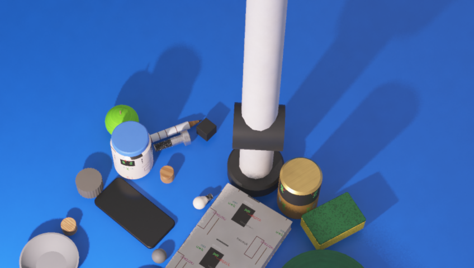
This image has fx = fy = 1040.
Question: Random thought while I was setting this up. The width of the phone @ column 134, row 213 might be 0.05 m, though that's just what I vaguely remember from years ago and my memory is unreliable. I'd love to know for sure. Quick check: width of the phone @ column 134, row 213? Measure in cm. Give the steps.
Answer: Depth ≈ 187.3 cm
Edge pixels: (122, 227), (146, 198)
Size in the image = √((146 - 122)² + (227 - 198)²) = 38 px
True size = depth · size in the image / focal length = 187.3 · 38 / 1040 = 6.8 cm
